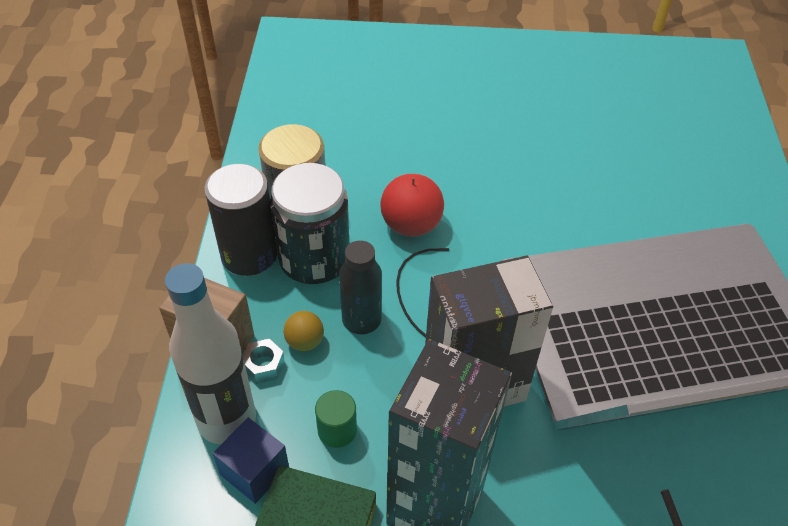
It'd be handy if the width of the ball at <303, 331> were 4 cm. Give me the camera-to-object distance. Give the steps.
Physical size ≈ 4.2 cm
Endpoints: (283, 331), (323, 331)
Size in pixels = 323 - 283 = 40 px
Focal length ≈ 820 px
Distance = focal length * physical size / size in pixels = 820 * 4.2 / 40 = 86.1 cm
